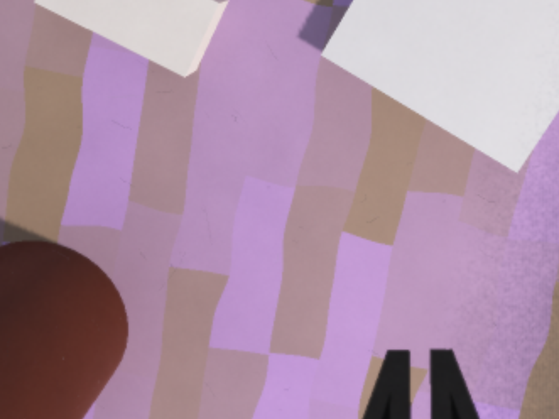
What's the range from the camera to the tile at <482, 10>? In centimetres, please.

30.3 centimetres

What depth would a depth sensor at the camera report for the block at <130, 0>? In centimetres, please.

31.5 centimetres

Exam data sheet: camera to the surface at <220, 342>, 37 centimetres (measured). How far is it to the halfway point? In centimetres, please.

18.5 centimetres

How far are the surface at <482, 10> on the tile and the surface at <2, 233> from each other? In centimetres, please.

21.7 centimetres

